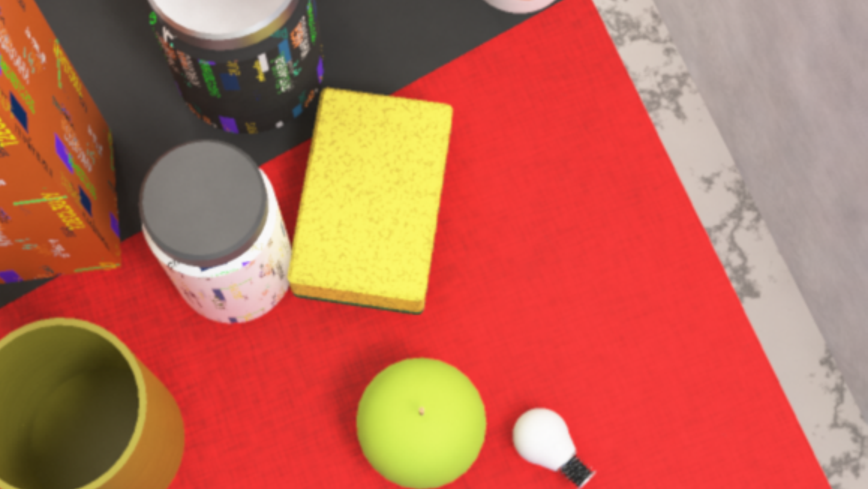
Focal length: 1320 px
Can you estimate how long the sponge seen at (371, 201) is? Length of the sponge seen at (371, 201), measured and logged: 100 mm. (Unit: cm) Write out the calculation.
Real span = 10.0 cm (given)
So the length is 10.0 cm.
